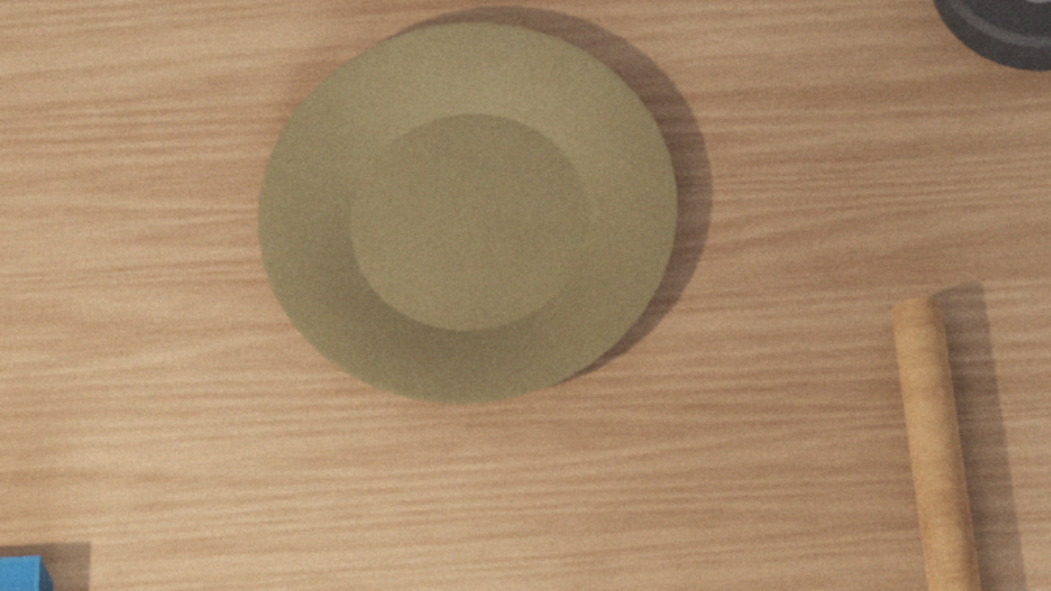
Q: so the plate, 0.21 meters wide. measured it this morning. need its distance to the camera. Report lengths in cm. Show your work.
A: True size ≈ 21.0 cm (your figure)
Edge pixels: (257, 224), (675, 202)
Apparent size = √((675 − 257)² + (224 − 202)²) = 419 px
Focal length ≈ 3940 px
Depth = focal length × true size ÷ apparent size = 3940 × 21.0 ÷ 419 = 197.5 cm
